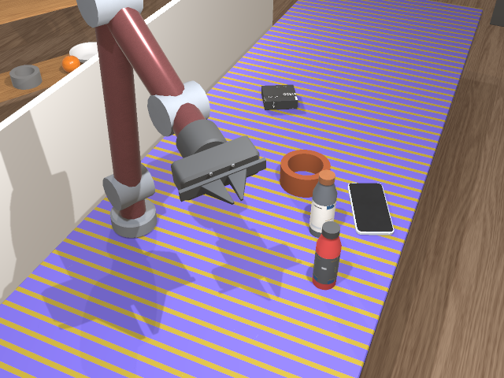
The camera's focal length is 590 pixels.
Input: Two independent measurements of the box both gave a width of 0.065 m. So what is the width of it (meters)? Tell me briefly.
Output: Edge to edge, the box spans 0.065 m.
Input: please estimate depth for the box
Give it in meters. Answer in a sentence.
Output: Along the camera's viewing axis, the box is 1.124 m out.
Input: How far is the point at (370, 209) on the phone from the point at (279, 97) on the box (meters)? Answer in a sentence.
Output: The segment joining the point at (370, 209) on the phone and the point at (279, 97) on the box has a length of 0.331 m.
